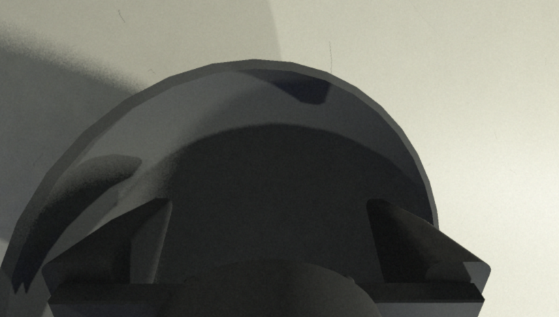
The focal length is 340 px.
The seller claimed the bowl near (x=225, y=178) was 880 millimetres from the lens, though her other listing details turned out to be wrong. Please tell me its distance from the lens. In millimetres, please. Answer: The camera is 167 millimetres from the bowl near (x=225, y=178).
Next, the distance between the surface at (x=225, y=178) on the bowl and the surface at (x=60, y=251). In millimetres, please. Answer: 75 millimetres
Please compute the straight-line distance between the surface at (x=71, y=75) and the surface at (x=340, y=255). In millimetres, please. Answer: 153 millimetres or so.
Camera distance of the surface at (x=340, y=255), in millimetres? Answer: Close to 178 millimetres.
